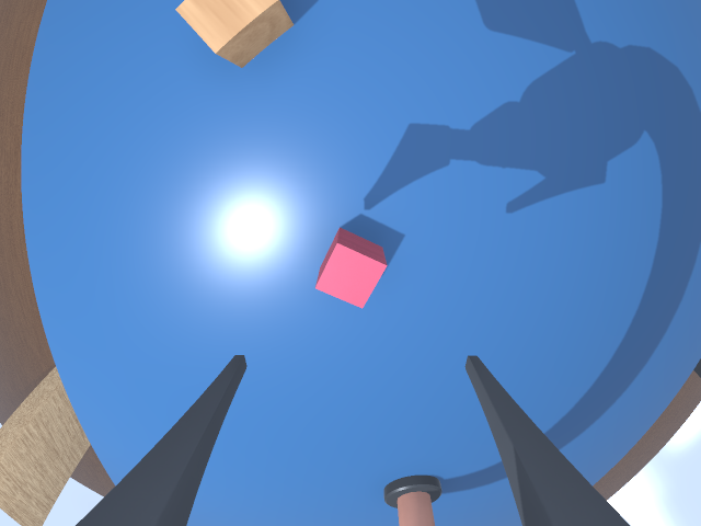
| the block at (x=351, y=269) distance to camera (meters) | 0.221 |
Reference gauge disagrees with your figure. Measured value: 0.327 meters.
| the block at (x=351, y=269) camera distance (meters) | 0.327 |
